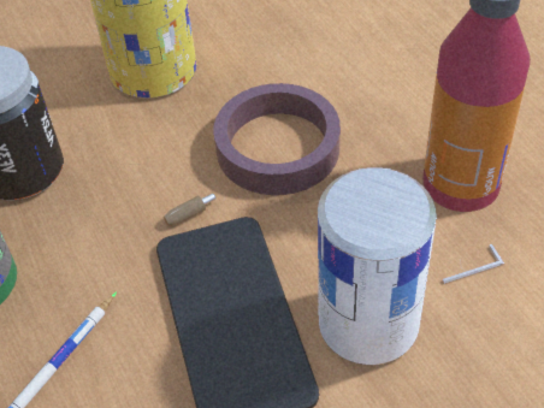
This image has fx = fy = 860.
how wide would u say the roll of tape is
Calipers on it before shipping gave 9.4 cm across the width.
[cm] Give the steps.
Actual size = 9.4 cm (as stated)
So the width is 9.4 cm.
